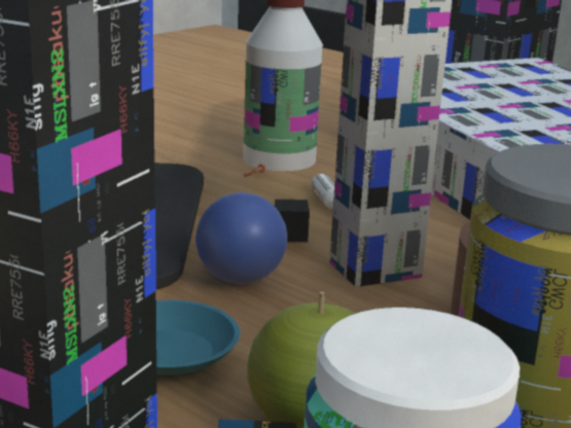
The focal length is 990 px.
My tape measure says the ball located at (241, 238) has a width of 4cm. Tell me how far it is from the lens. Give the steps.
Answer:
Physical span ≈ 4.0 cm (as stated)
Edges: (195, 238), (286, 238)
Span in pixels = 286 - 195 = 91 px
Depth = focal length × physical span / span in pixels = 990 × 4.0 / 91 = 43.5 cm
